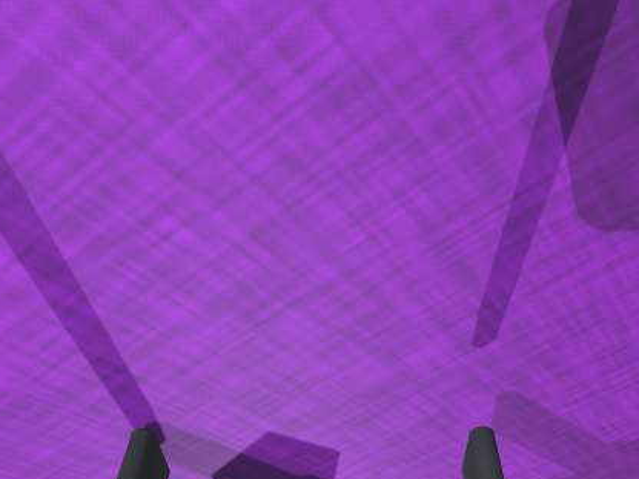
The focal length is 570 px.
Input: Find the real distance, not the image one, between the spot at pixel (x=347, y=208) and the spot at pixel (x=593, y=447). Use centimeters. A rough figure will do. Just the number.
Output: 14
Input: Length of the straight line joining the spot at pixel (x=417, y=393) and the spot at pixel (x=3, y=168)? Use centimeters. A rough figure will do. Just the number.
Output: 10
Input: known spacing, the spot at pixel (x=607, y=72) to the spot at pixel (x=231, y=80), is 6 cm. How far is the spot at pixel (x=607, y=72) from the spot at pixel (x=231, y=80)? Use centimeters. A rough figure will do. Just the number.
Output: 6
